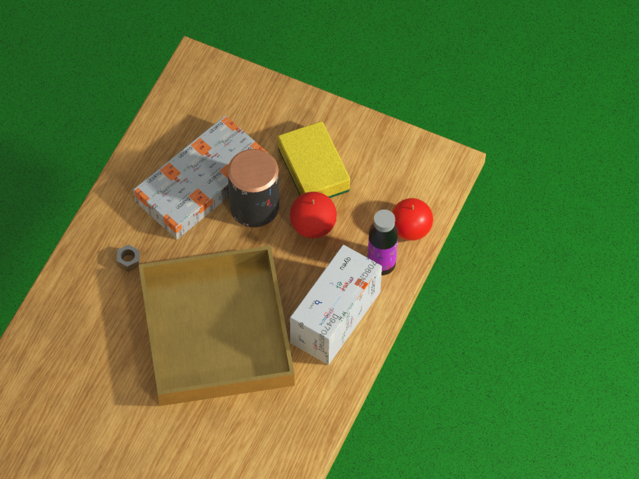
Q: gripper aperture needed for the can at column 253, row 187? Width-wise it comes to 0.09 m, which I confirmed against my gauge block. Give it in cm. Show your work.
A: True size = 9.0 cm (given)
Answer: 9.0 cm
